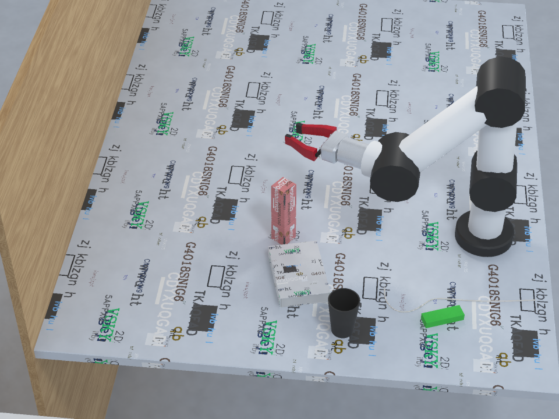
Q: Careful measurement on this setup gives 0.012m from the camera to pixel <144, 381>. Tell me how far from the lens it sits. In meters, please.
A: Roughly 3.51m. The 0.012m figure must have the wrong number or unit.
